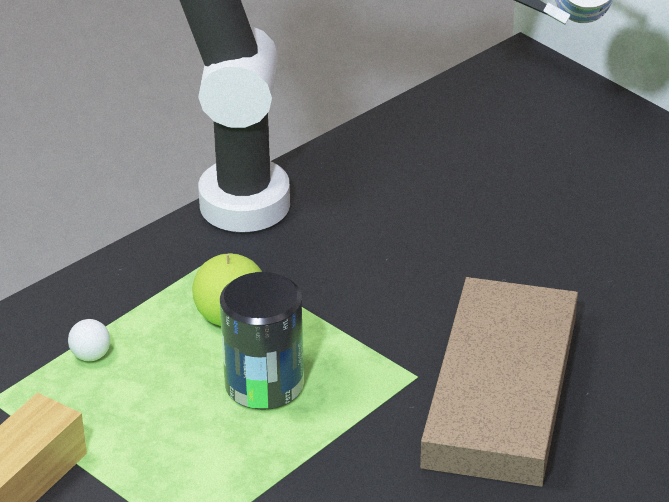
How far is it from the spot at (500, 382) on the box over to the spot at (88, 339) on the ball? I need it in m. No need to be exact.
about 0.4 m
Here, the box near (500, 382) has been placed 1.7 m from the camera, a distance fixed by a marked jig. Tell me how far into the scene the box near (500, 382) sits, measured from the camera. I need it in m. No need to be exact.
1.7 m
